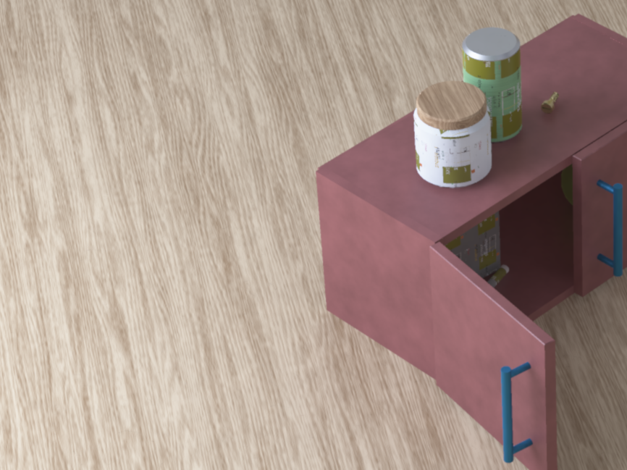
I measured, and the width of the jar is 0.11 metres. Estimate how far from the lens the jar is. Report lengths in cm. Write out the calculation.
Actual size ≈ 11.0 cm (from the question)
Endpoints: (415, 135), (490, 133)
Size in pixels = √((490 - 415)² + (135 - 133)²) = 75 px
Focal length ≈ 2770 px
Distance from the camera = focal length × actual size / size in pixels = 2770 × 11.0 / 75 = 406.3 cm
